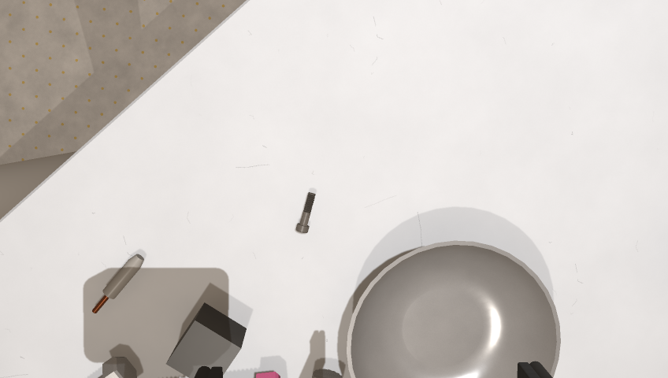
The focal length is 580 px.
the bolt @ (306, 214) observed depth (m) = 0.425
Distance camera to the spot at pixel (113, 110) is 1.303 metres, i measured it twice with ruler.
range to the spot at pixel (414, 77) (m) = 0.423
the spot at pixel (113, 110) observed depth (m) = 1.303
